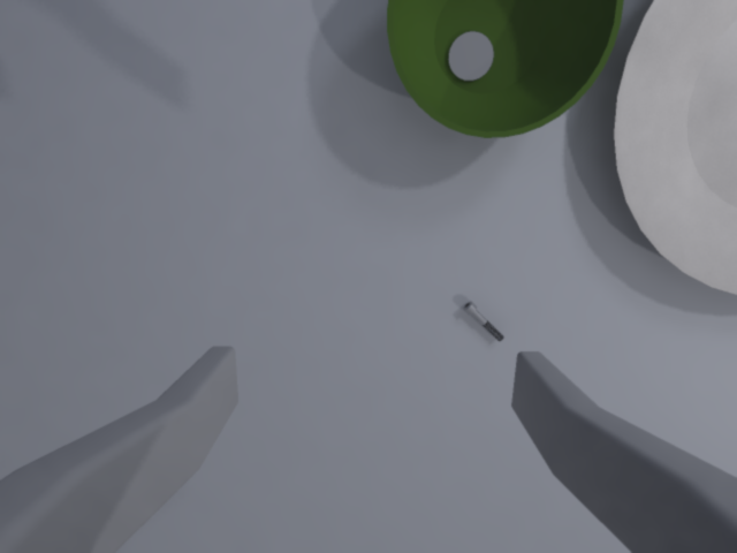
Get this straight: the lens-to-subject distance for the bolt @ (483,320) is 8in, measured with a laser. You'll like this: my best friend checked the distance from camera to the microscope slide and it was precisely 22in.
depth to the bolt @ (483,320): 8in
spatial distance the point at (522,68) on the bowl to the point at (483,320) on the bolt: 4in
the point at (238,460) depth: 10in
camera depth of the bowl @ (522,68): 7in
